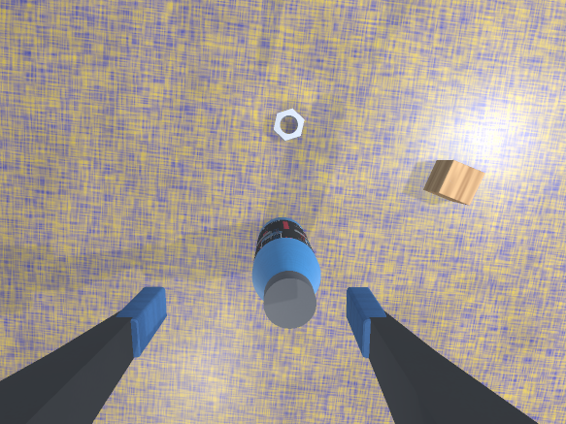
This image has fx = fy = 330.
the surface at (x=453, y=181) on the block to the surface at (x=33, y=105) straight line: 0.392 m
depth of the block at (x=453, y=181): 0.299 m
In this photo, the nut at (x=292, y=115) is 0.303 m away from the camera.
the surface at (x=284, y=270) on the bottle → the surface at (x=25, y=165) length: 0.284 m
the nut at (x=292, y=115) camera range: 0.303 m
